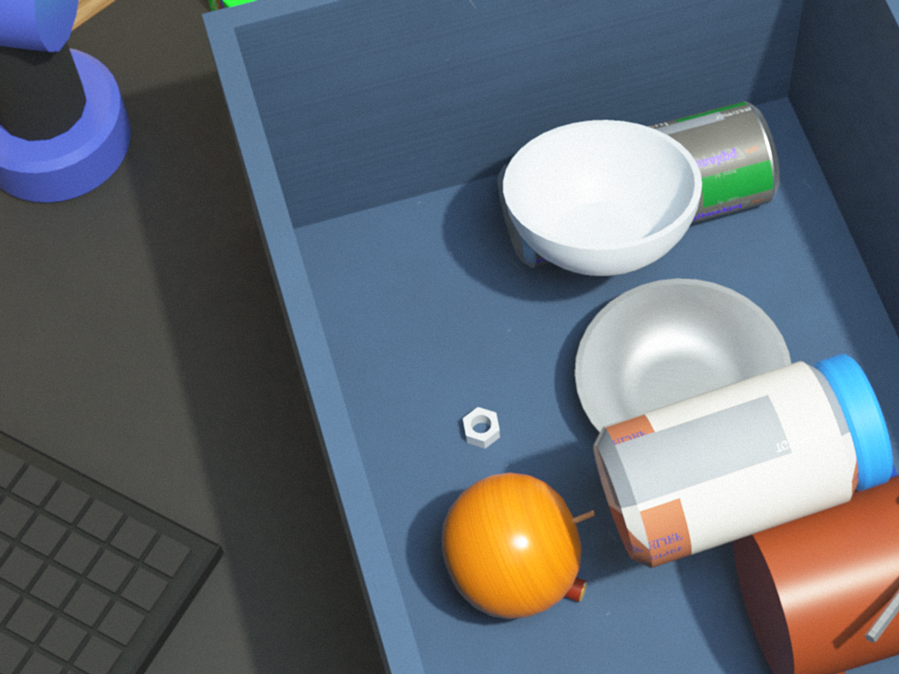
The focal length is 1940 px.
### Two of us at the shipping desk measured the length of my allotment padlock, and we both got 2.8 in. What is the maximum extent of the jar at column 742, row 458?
4.6 in or so.

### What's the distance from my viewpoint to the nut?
The camera is 37.1 in from the nut.

